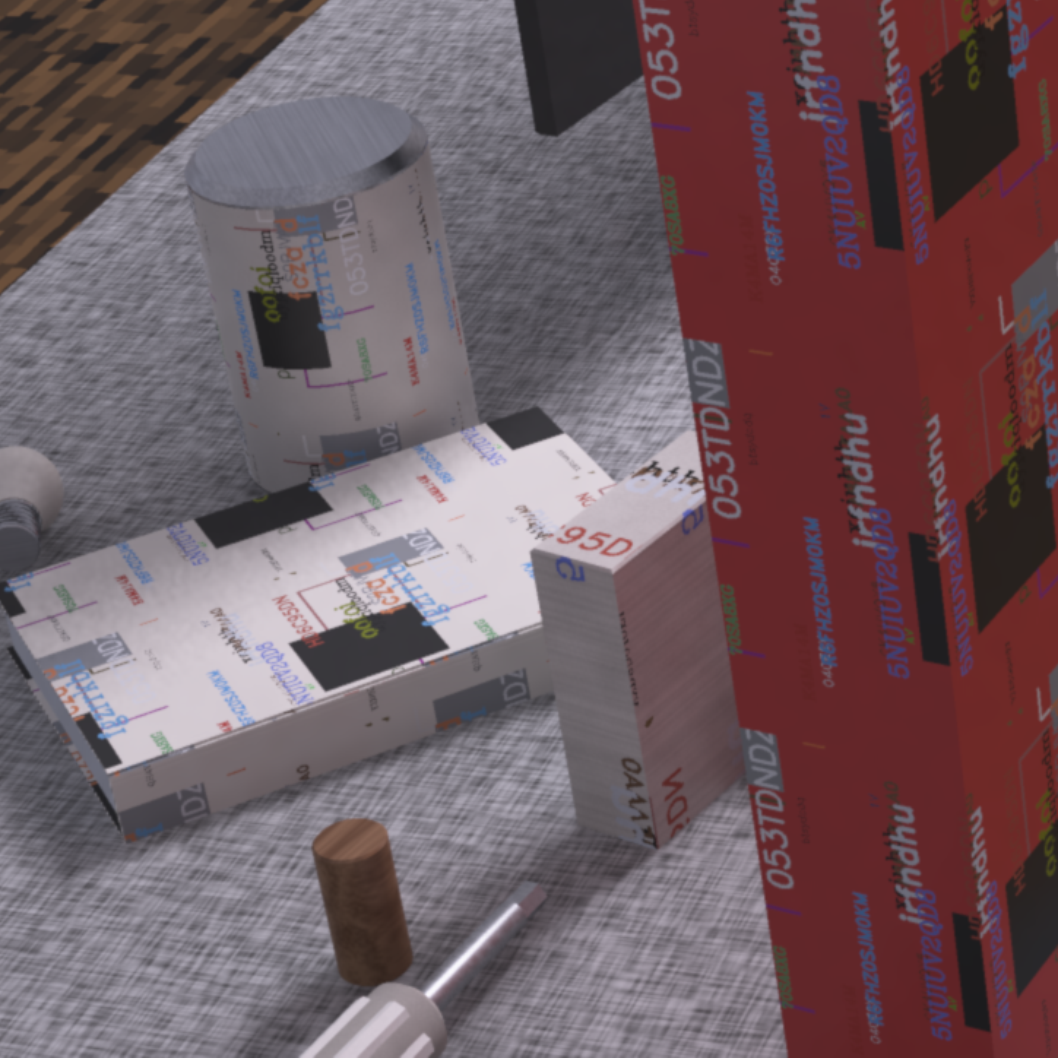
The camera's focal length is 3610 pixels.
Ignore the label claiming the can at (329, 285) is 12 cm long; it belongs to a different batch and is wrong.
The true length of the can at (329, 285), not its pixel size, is 11 cm.
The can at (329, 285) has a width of 7 cm.
